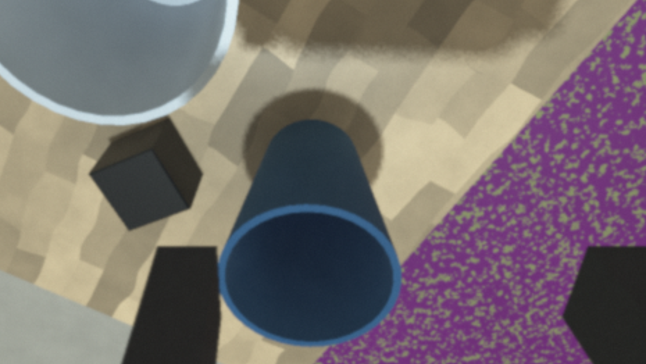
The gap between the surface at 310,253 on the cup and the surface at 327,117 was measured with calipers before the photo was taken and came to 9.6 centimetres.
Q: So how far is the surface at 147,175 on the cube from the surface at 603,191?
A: I get 32.7 centimetres.
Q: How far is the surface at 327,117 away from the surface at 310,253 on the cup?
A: It comes to 9.6 centimetres.
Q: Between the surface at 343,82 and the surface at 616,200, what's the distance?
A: Straight line: 22.3 centimetres.
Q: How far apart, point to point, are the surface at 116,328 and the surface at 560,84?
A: Straight line: 201.1 centimetres.
